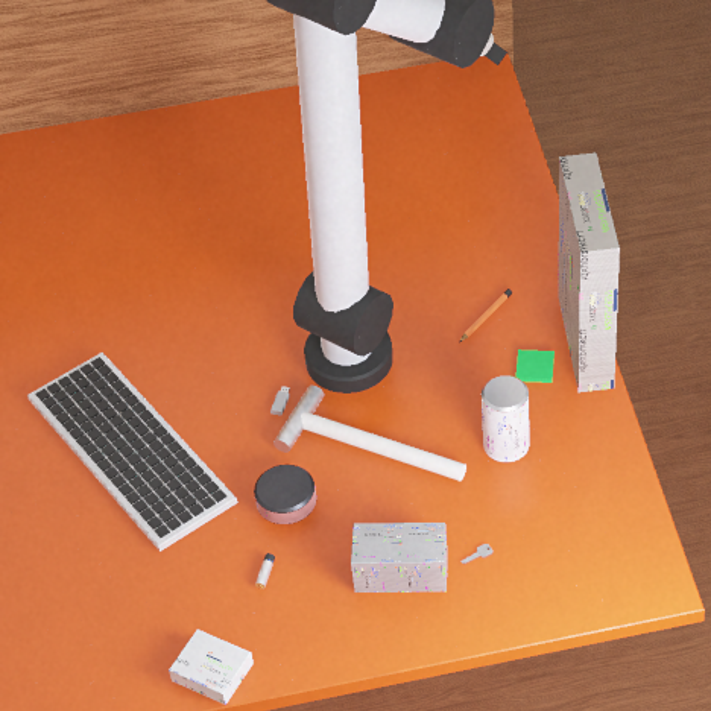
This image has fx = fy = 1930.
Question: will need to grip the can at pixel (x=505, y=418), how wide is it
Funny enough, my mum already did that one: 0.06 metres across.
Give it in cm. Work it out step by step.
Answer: Physical size = 6.0 cm (from the question)
There's nothing to calculate: the width is 6.0 cm.
